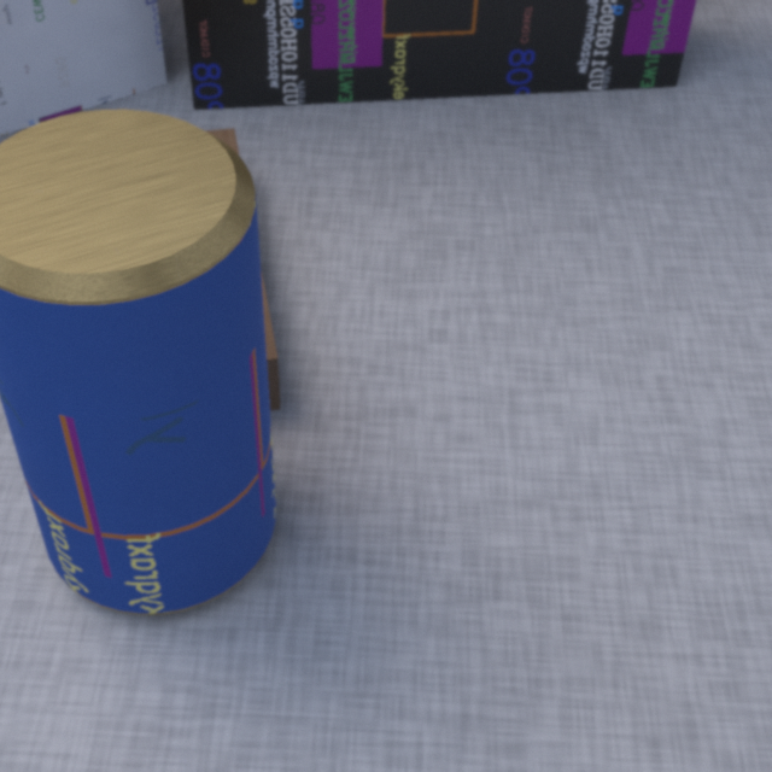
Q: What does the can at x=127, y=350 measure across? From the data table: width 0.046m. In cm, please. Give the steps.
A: Real span = 4.6 cm, as given
There's nothing to calculate: the width is 4.6 cm.
